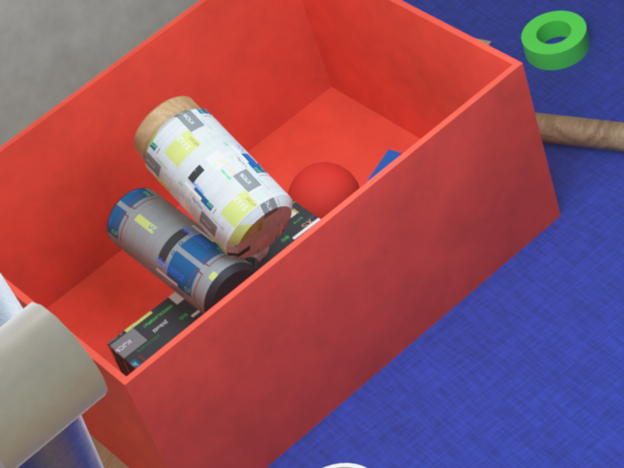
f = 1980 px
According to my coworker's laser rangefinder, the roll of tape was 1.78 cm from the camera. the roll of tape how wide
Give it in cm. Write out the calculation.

1.78 cm can't be right, so I'll go by the picture.
Depth ≈ 177.6 cm
Edges: (524, 48), (587, 32)
Size in the image = √((587 − 524)² + (48 − 32)²) = 65 px
Real size = depth × size in the image ÷ focal length = 177.6 × 65 ÷ 1980 = 5.8 cm
